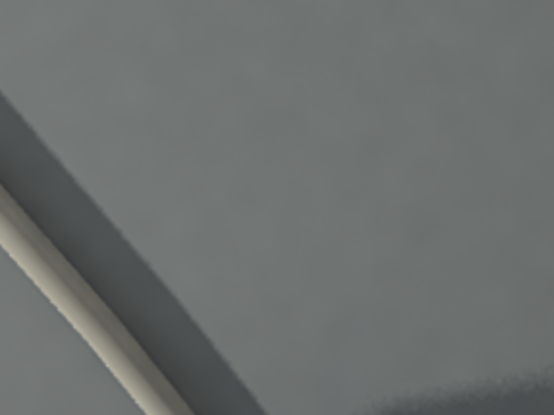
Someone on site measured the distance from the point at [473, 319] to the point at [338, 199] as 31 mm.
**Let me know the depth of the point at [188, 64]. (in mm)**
About 148 mm.

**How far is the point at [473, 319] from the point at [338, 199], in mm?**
31 mm.

